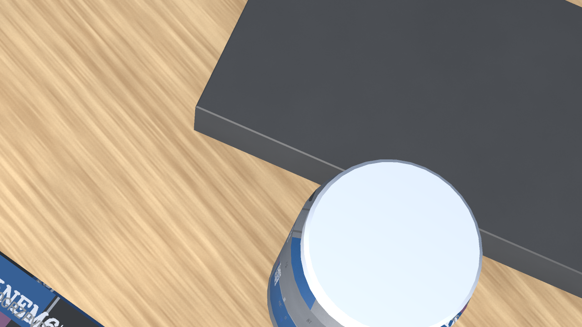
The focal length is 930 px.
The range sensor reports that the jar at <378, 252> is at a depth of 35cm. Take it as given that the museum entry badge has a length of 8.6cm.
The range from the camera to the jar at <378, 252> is 35cm.
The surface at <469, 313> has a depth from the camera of 46.8cm.
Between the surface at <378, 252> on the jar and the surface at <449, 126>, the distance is 13.1cm.
